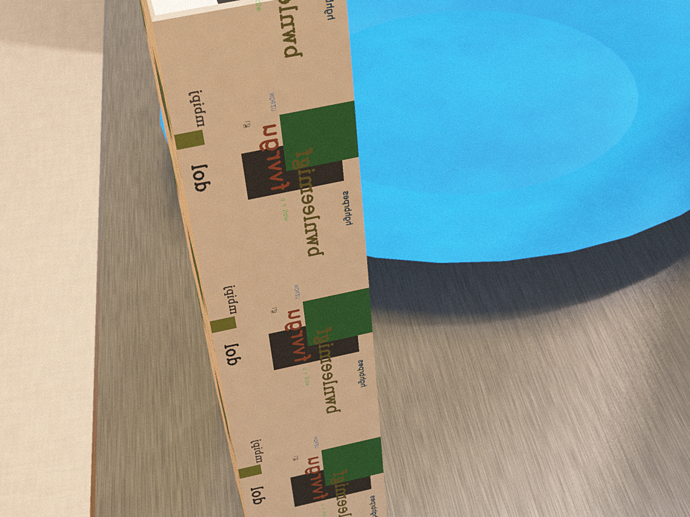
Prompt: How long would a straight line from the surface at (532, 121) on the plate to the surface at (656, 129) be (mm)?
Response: Somewhere around 52 millimetres.

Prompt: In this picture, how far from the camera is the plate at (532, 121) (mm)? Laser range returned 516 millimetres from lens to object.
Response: The depth is 516 millimetres.

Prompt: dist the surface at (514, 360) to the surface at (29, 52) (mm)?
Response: I get 2260 millimetres.

